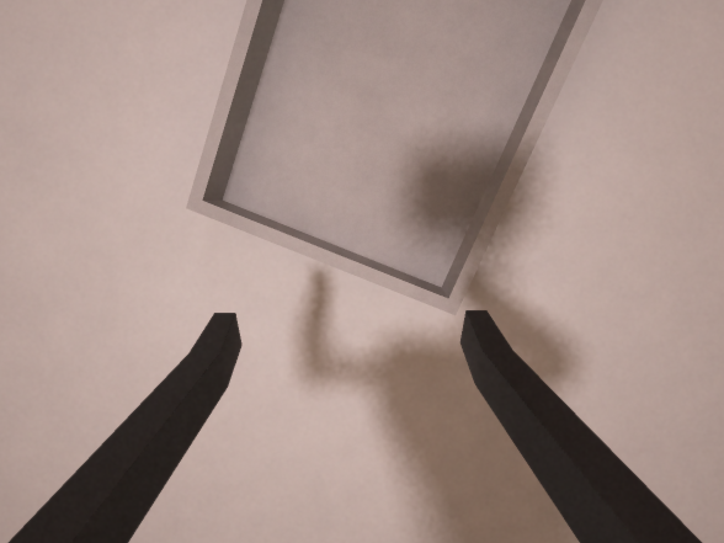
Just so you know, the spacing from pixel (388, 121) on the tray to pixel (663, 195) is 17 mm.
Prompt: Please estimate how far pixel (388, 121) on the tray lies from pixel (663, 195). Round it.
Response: About 17 cm, going by the photo. Is 17 mm a typo?

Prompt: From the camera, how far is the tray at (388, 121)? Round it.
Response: 24 cm.

